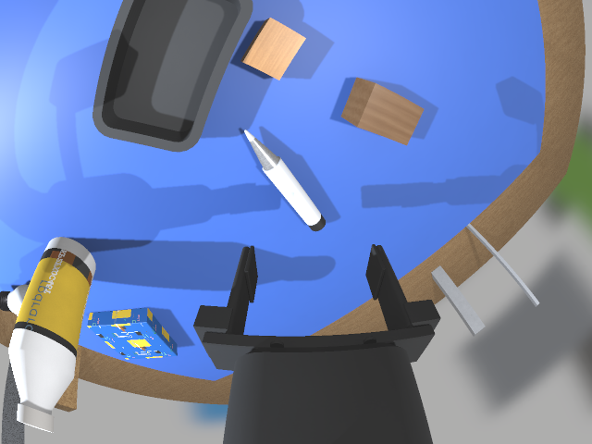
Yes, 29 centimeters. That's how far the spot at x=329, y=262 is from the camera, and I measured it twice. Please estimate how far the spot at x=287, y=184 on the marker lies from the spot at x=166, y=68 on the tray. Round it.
Around 12 centimeters
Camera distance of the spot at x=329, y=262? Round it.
29 centimeters
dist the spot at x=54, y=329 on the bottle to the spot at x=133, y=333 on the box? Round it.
Around 15 centimeters
